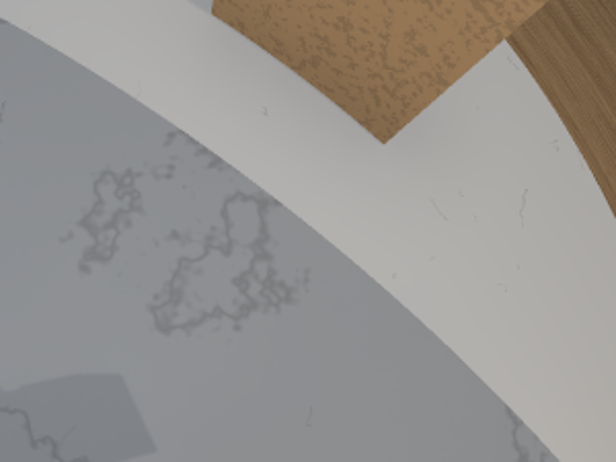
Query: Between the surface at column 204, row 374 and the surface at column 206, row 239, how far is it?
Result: ~3.7 cm
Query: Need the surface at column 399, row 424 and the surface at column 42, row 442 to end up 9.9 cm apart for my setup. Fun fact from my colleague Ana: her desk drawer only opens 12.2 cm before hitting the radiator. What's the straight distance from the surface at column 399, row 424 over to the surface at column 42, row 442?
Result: ~10.2 cm
